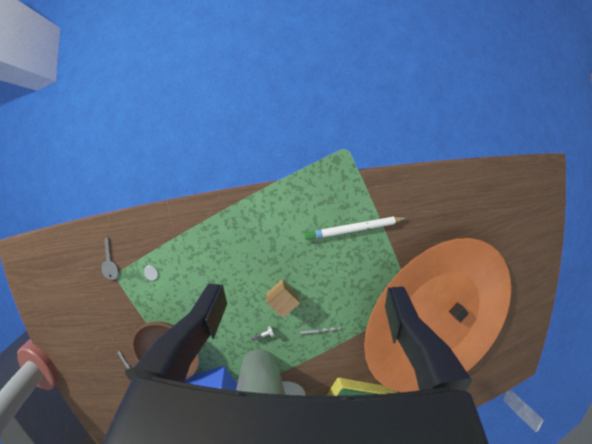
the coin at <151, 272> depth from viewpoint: 33 centimeters
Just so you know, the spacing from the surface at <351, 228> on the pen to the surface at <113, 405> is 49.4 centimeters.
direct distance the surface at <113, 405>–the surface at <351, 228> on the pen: 49.4 centimeters
